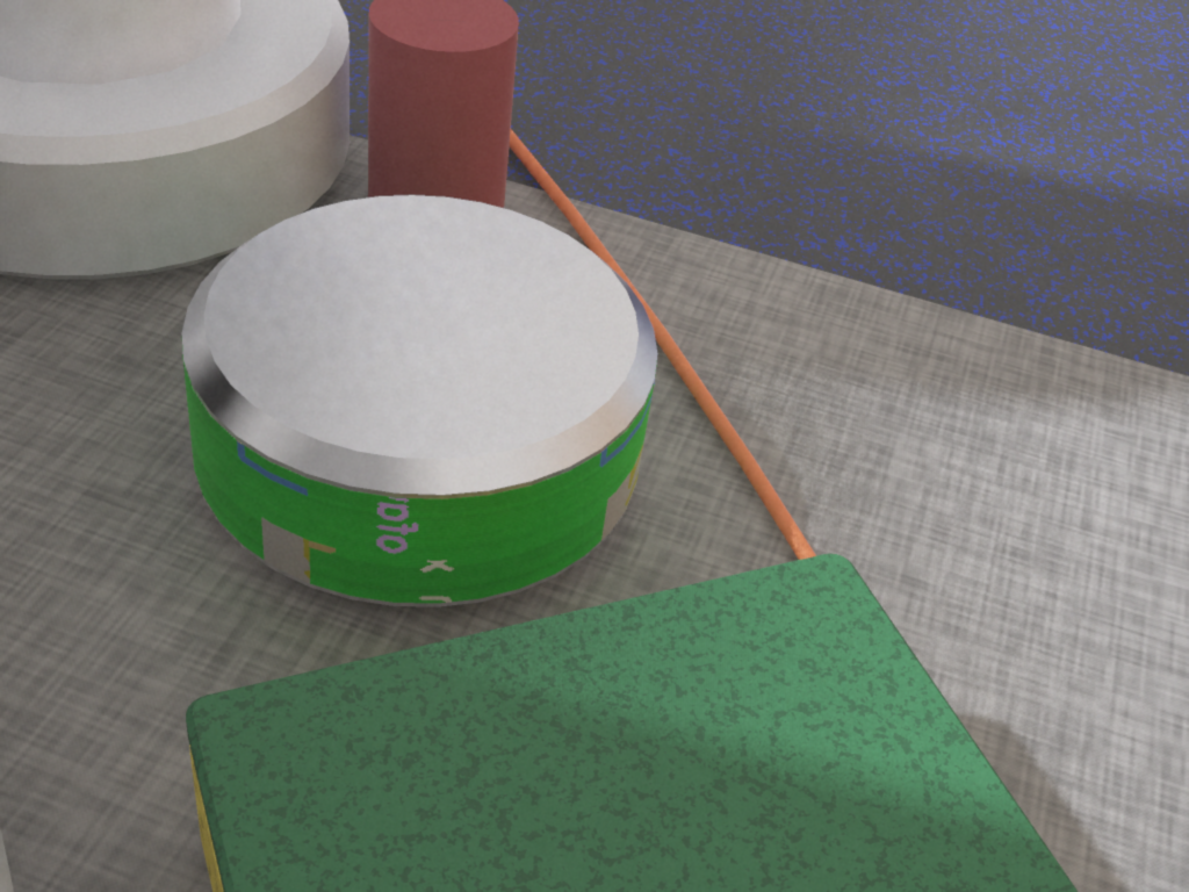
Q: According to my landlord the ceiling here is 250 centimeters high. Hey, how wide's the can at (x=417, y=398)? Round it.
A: 8 centimeters
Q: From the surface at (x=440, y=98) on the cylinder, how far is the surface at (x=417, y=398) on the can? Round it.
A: 10 centimeters
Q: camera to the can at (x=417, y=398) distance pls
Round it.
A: 24 centimeters
